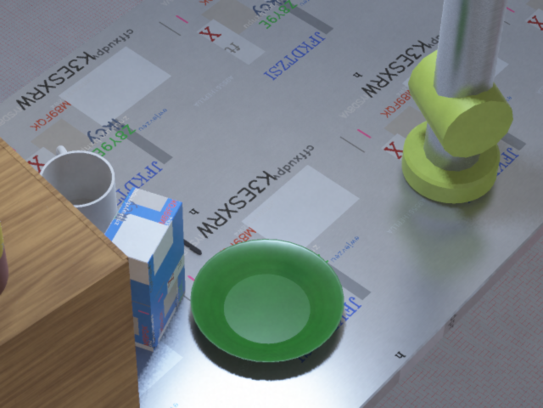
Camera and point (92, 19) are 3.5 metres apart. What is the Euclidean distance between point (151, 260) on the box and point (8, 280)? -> 0.32 metres
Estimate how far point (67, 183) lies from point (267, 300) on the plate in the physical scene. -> 0.32 metres
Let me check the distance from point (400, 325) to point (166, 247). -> 0.34 metres
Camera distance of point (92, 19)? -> 3.5 metres
